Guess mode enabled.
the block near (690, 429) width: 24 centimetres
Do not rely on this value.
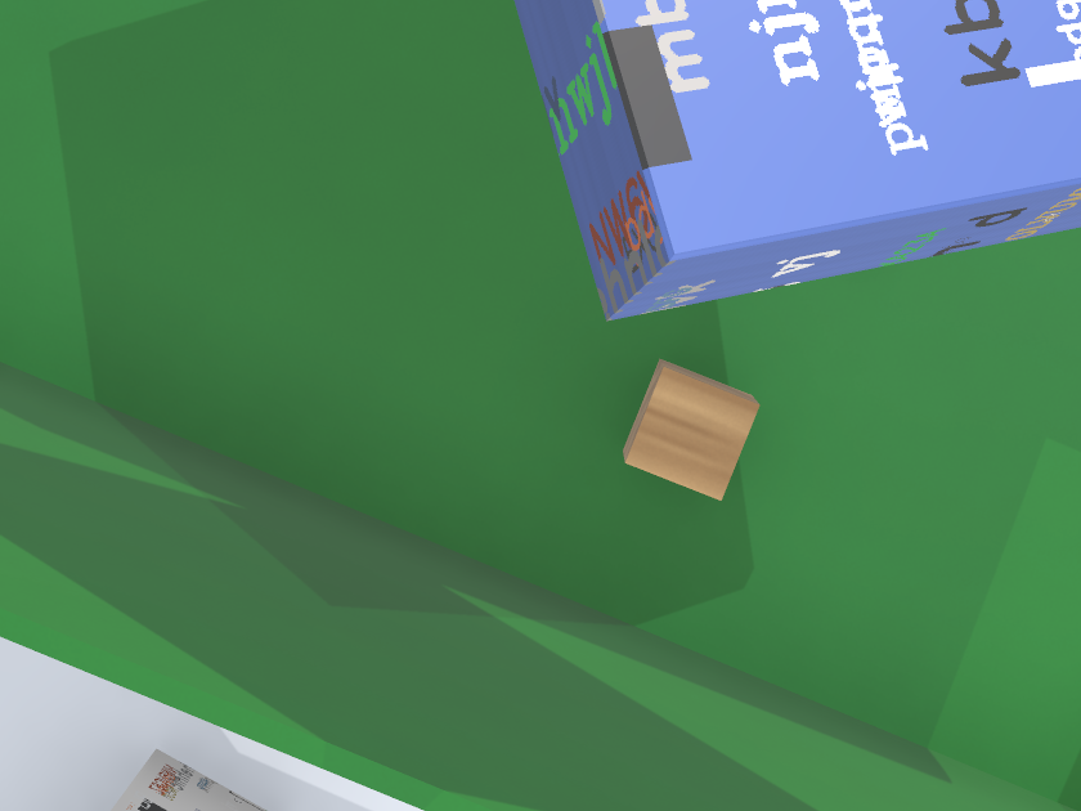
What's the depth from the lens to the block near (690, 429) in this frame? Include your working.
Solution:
Real size ≈ 2.7 cm
Opposite edges: (640, 409), (742, 450)
Size in pixels = sqrt((742 - 640)^2 + (450 - 409)^2) = 110 px
Focal length ≈ 2280 px
Depth = focal length * real size / size in pixels = 2280 * 2.7 / 110 = 56.0 cm
